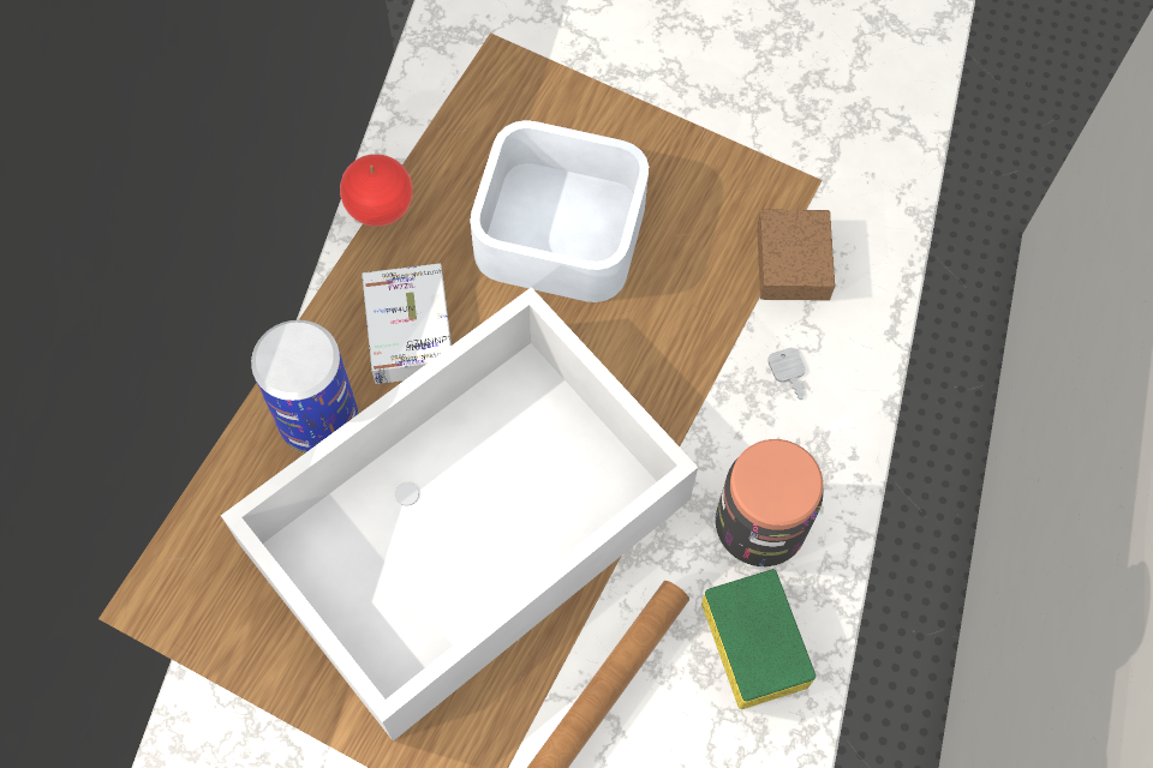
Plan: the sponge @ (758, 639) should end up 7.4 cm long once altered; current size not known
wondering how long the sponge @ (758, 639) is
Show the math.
Depth ≈ 113.1 cm
Edge pixels: (737, 579), (779, 697)
Apparent size = sqrt((779 - 737)^2 + (697 - 579)^2) = 125 px
Focal length ≈ 1510 px
Real size = depth * apparent size / focal length = 113.1 * 125 / 1510 = 9.4 cm
